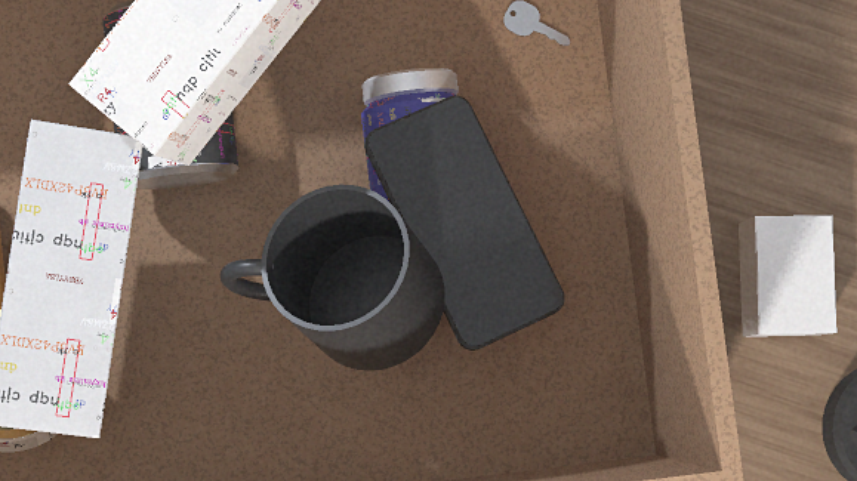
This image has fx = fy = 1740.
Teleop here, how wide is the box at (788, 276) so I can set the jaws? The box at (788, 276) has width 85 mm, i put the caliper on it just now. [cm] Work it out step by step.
True span = 8.5 cm (your figure)
Answer: 8.5 cm
